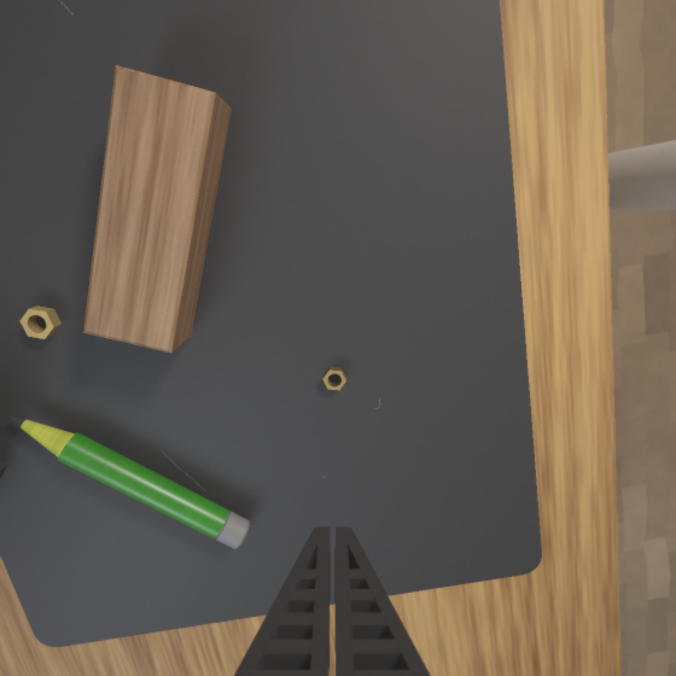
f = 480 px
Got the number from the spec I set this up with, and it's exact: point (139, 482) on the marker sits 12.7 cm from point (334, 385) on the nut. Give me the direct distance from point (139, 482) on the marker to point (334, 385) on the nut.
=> 12.7 cm
